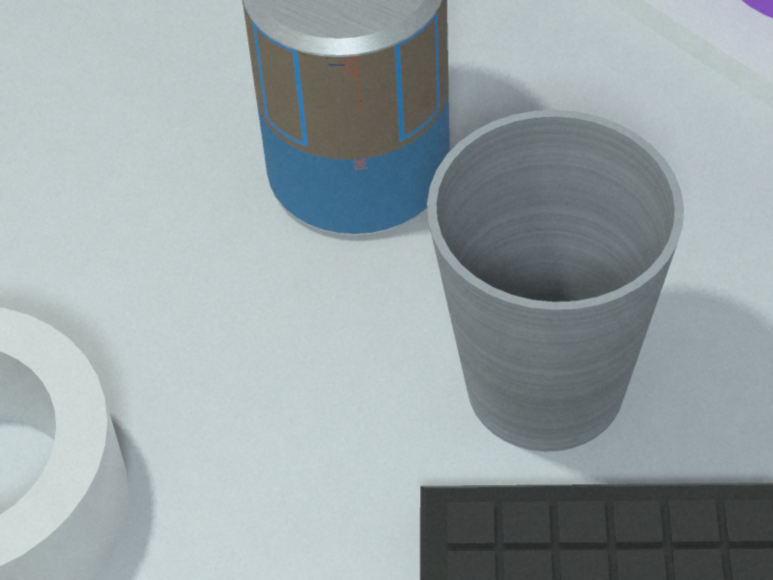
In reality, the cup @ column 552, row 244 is 7.8 centimetres wide.
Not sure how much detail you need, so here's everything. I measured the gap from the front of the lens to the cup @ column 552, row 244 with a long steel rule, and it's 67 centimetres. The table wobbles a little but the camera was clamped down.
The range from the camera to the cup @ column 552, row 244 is 67 centimetres.
